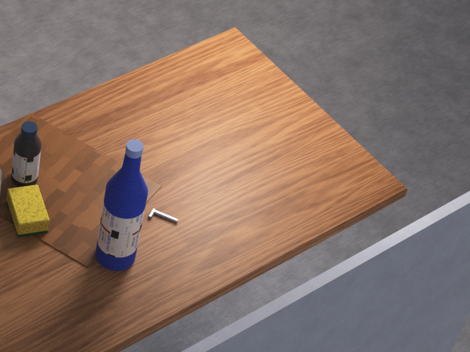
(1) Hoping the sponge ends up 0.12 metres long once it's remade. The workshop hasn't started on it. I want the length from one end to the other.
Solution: 0.1 metres
